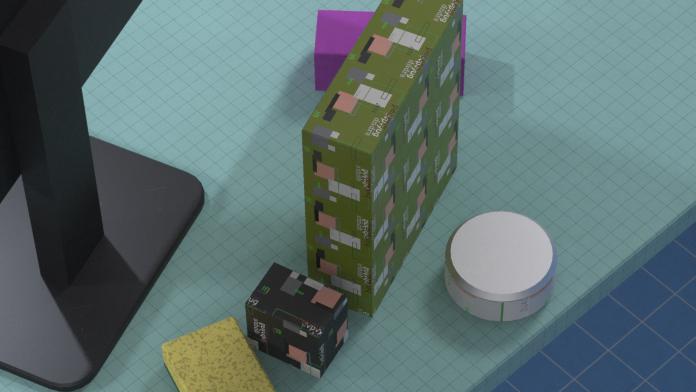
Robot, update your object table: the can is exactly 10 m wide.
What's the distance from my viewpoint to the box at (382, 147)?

1.69 m

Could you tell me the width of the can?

It looks closer to 0.08 m, so I'd double-check that 10 m.

